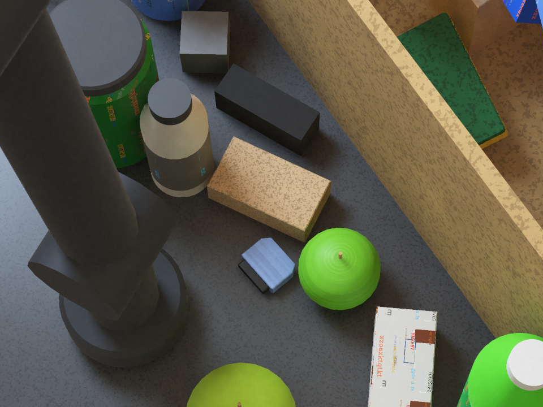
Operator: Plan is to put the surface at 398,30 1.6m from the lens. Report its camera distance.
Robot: 1.361m
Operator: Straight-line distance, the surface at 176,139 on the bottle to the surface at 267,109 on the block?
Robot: 0.11m
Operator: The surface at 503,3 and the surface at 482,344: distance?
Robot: 0.254m
